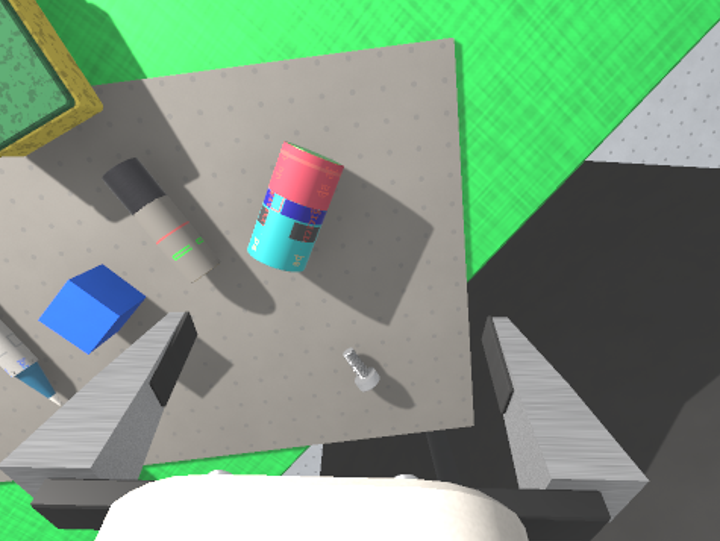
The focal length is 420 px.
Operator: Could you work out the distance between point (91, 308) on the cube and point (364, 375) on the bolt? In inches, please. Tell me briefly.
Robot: About 6.2 inches.
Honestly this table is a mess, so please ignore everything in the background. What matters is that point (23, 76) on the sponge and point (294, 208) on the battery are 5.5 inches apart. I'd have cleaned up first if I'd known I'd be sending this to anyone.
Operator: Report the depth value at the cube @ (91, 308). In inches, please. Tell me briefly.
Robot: The camera is 9.1 inches from the cube @ (91, 308).
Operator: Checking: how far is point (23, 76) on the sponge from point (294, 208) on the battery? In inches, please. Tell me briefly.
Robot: You said it's 5.5 inches.
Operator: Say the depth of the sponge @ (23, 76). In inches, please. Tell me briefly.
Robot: The camera is 7.9 inches from the sponge @ (23, 76).
